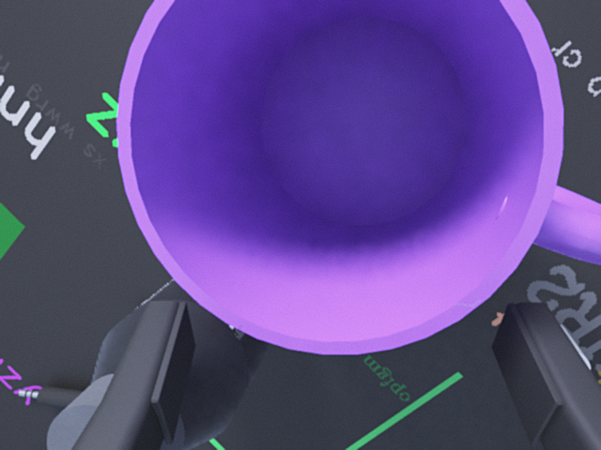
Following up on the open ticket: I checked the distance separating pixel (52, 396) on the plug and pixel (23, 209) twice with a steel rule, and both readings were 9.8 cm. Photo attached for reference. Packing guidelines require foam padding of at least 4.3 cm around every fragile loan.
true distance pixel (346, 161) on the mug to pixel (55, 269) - 15.4 cm
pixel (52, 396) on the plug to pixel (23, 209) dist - 9.8 cm
